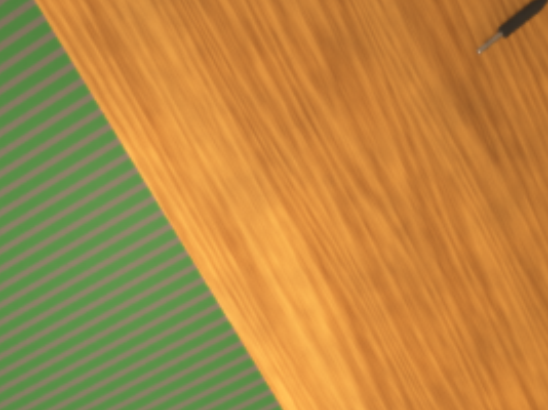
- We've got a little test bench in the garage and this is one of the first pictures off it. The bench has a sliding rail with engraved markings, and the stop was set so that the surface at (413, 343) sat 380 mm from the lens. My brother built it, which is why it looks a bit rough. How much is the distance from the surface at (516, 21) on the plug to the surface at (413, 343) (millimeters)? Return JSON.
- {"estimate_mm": 194}
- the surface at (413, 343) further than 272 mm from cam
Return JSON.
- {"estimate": true}
